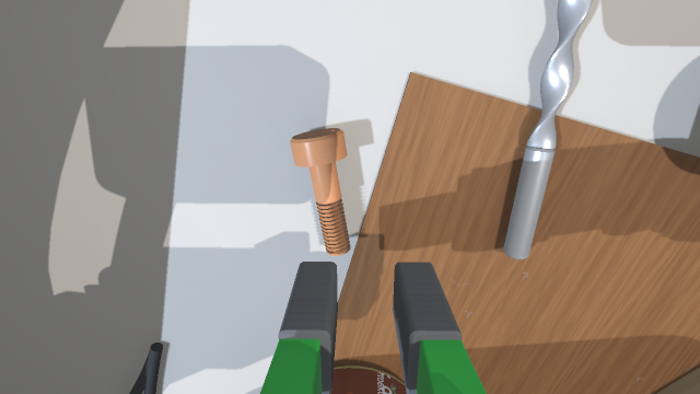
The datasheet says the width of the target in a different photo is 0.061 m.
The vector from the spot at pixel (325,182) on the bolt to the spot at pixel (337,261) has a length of 0.034 m.
